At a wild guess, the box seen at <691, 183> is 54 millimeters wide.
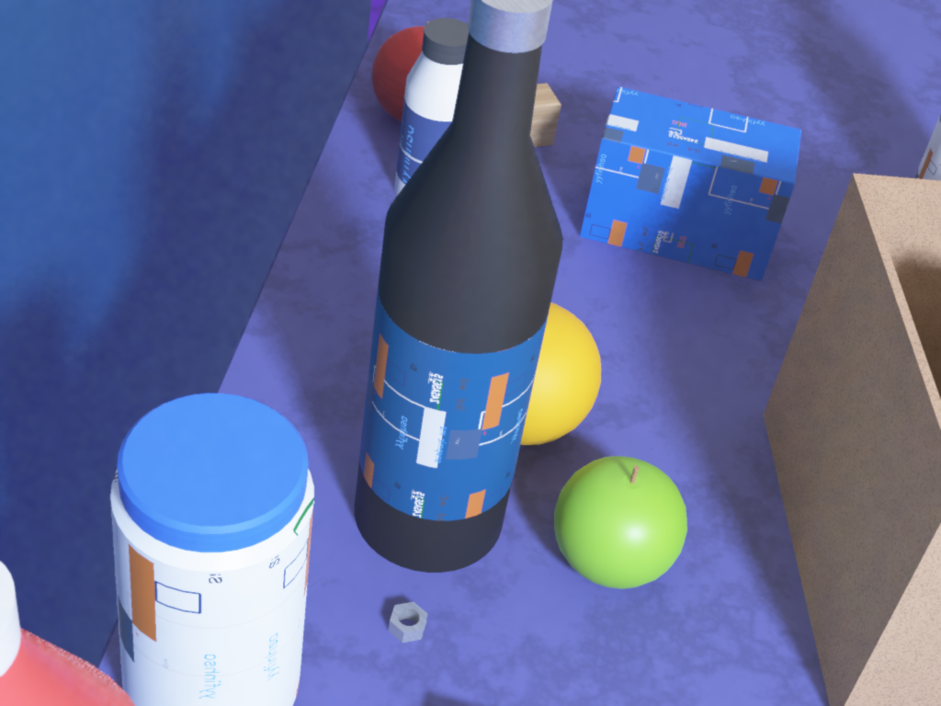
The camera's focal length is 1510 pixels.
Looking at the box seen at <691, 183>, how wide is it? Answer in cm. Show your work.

Depth ≈ 89.7 cm
Edges: (597, 161), (787, 206)
Size in the image = √((787 − 597)² + (206 − 161)²) = 195 px
Real size = depth × size in the image ÷ focal length = 89.7 × 195 ÷ 1510 = 11.6 cm
